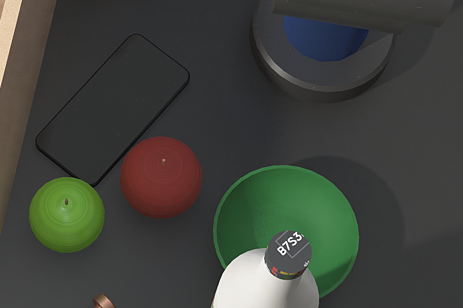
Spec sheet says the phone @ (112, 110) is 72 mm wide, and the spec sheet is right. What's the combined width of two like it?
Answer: 144 mm
